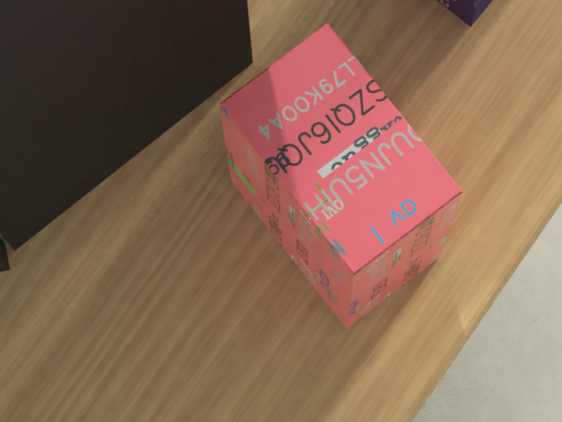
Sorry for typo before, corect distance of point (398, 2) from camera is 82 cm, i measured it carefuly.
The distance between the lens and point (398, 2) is 82 cm.
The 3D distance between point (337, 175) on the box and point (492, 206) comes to 13.5 cm.
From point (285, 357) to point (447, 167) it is 9.3 cm.
